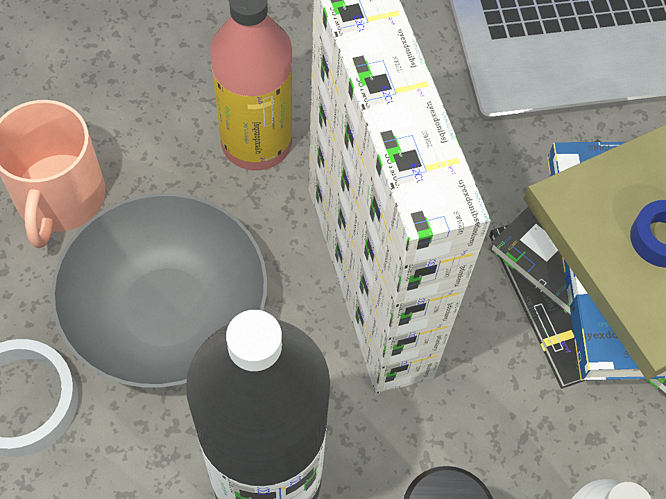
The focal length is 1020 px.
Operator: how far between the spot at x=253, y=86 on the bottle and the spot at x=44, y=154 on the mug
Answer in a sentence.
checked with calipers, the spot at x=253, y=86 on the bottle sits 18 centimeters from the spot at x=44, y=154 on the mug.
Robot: In the real scene, the spot at x=253, y=86 on the bottle and the spot at x=44, y=154 on the mug are separated by 18 centimeters, point to point.
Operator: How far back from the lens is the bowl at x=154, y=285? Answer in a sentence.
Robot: The bowl at x=154, y=285 has a depth from the camera of 69 centimeters.
